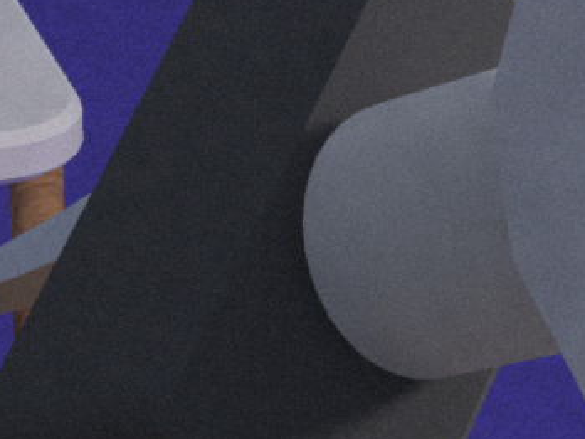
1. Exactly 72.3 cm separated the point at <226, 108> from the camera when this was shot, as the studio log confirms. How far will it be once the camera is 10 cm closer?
62.3 cm
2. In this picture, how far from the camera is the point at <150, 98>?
Around 75.2 cm
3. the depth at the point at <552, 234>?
Around 58.2 cm
